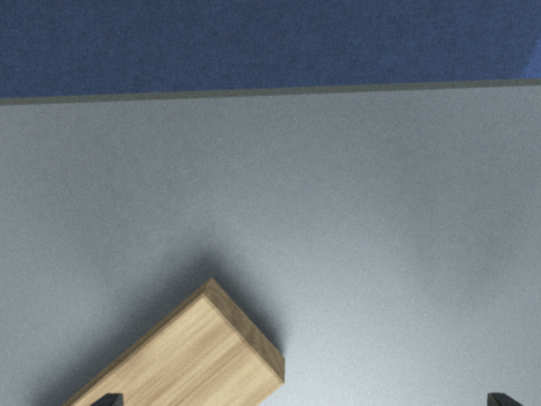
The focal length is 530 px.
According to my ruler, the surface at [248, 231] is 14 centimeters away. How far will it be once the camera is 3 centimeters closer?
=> 11 centimeters
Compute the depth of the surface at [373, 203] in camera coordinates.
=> approx. 13.8 centimeters
